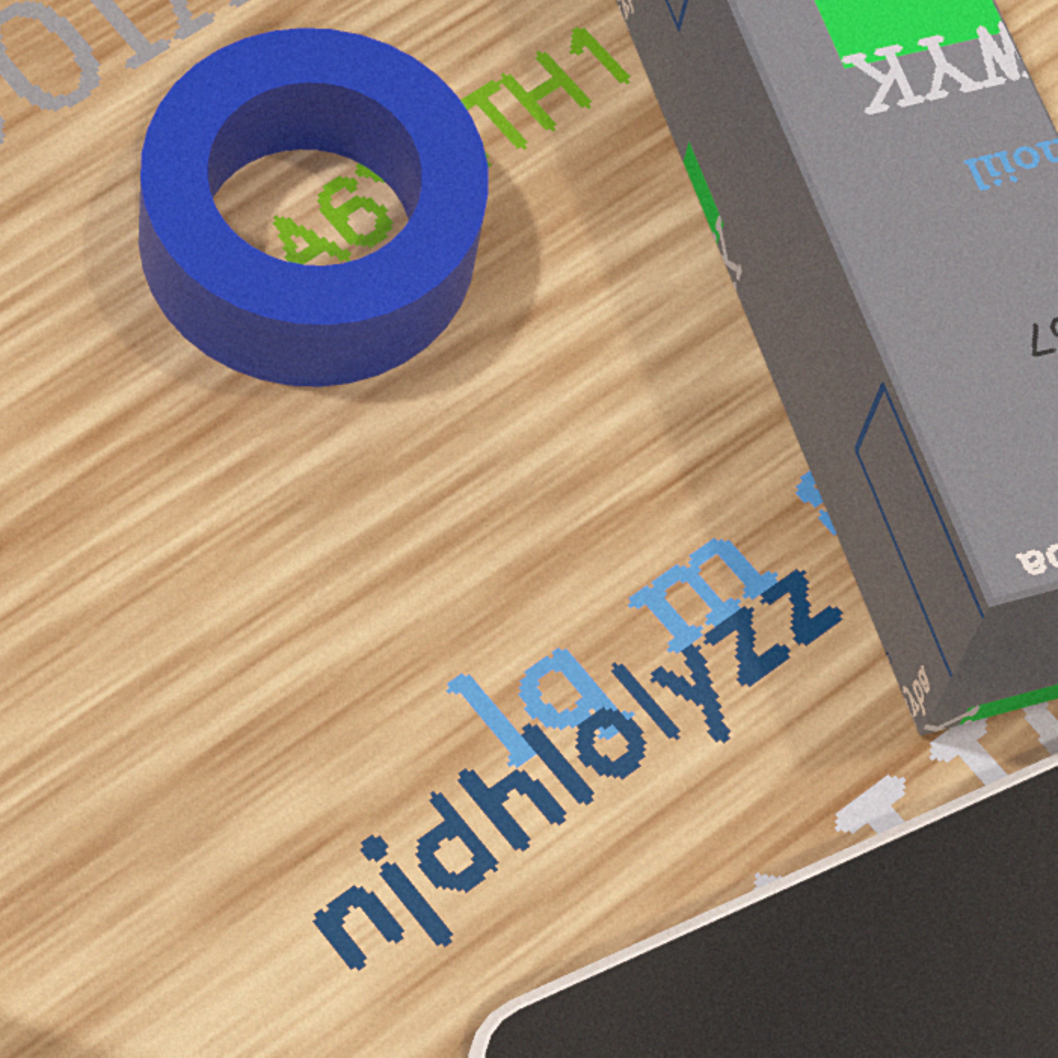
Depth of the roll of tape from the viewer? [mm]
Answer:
536
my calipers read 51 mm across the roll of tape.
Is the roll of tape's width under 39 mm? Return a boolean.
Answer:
False
